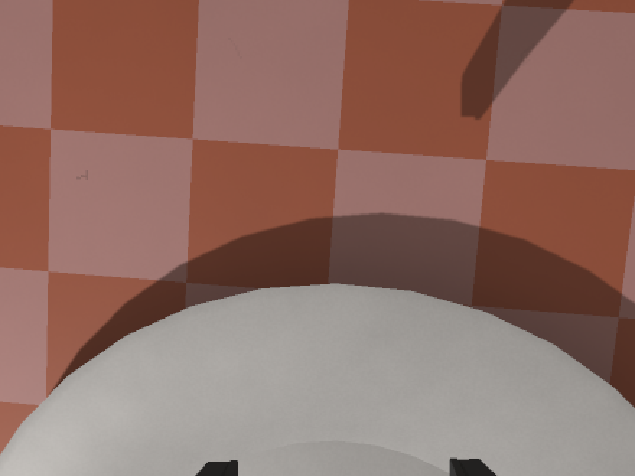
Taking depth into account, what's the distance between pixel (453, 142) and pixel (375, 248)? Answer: Approx. 3.7 centimetres.
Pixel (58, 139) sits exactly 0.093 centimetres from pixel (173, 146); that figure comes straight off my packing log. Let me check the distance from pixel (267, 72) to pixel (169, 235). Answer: Approx. 5.5 centimetres.
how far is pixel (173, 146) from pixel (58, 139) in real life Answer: It looks closer to 3.4 centimetres, so I'd double-check that 0.093 centimetres.
